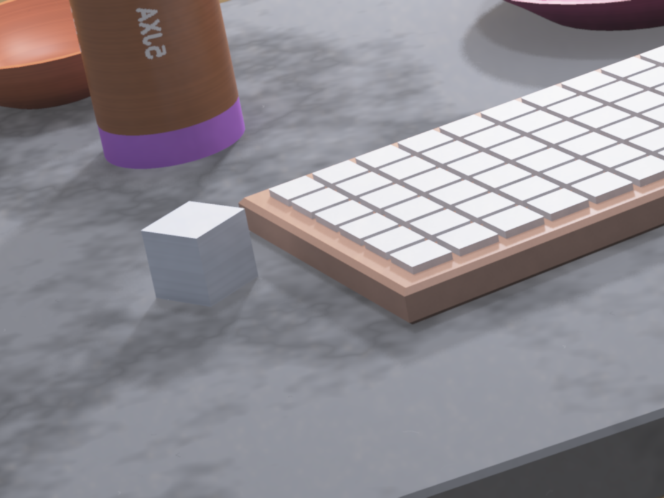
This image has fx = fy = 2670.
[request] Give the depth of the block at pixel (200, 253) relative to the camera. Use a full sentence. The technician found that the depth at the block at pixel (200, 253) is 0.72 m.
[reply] The camera sees the block at pixel (200, 253) at a depth of 0.72 m.
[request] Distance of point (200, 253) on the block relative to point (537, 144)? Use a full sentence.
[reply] Going straight from point (200, 253) on the block to point (537, 144) covers 0.11 m.
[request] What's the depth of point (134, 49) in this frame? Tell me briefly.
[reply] Point (134, 49) is at a depth of 0.82 m.
